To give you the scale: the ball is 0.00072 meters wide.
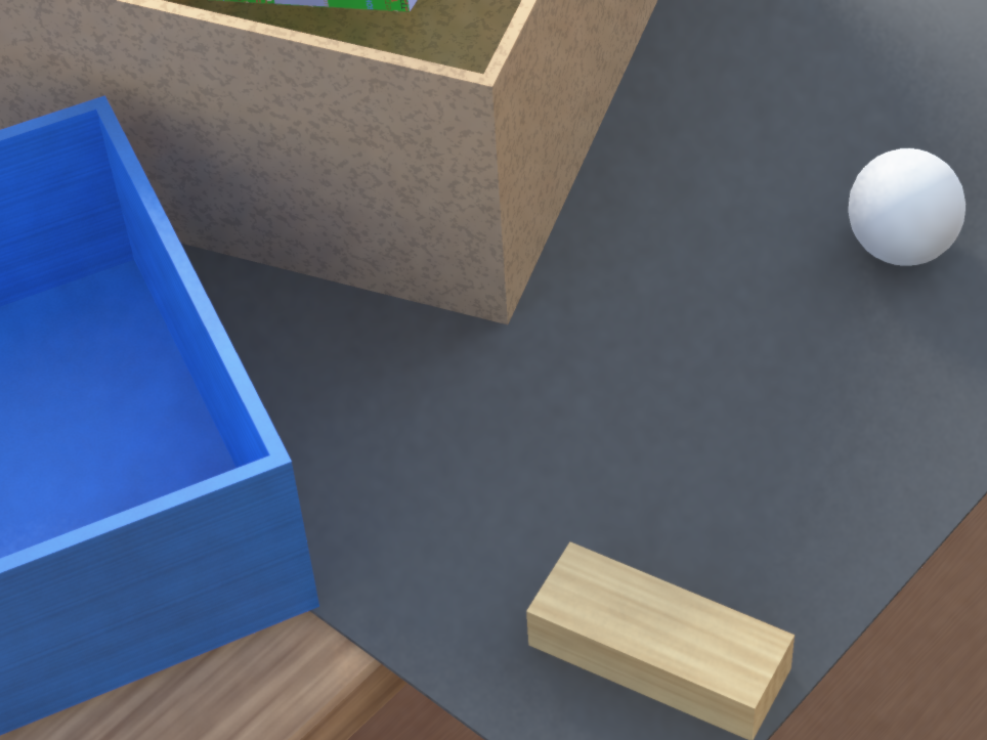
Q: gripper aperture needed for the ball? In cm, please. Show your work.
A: 0.00072 meters can't be right, so I'll go by the picture.
Distance from the camera: about 84.5 cm
Edges: (855, 181), (958, 232)
Apparent size = sqrt((958 - 855)^2 + (232 - 181)^2) = 115 px
Focal length: about 2330 px
True size = distance from the camera * apparent size / focal length = 84.5 * 115 / 2330 = 4.2 cm
